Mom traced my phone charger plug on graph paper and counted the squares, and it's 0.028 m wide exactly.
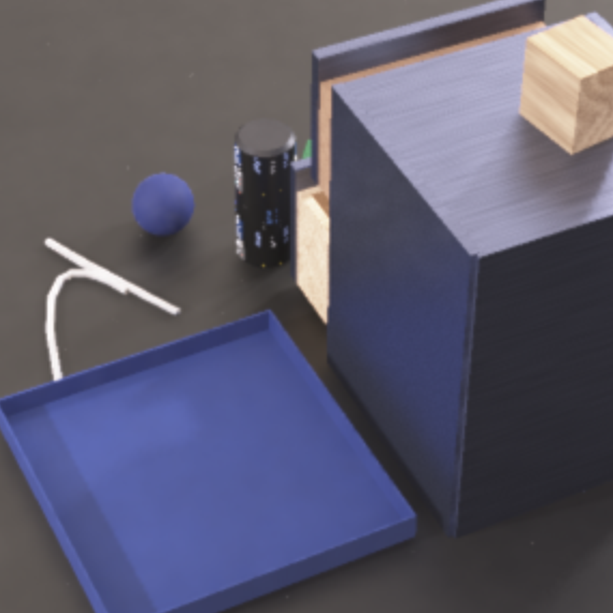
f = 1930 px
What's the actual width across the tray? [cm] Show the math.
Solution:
Depth: about 153.4 cm
Edges: (51, 527), (342, 415)
Size in the image = sqrt((342 - 51)^2 + (527 - 415)^2) = 312 px
Actual size = depth * size in the image / focal length = 153.4 * 312 / 1930 = 24.8 cm
